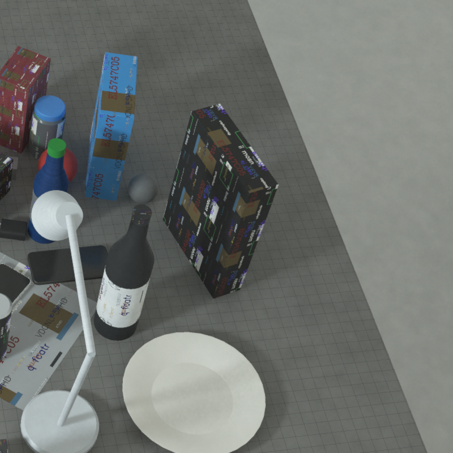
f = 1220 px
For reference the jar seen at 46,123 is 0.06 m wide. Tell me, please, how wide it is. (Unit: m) 0.06 m.
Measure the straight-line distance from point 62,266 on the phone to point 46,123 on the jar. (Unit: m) Roughly 0.27 m.
